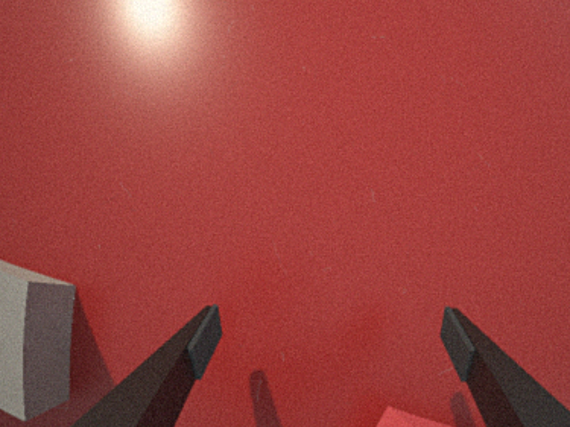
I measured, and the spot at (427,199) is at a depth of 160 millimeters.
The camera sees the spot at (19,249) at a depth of 143 millimeters.
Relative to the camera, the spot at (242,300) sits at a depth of 146 millimeters.
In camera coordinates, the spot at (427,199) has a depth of 160 millimeters.
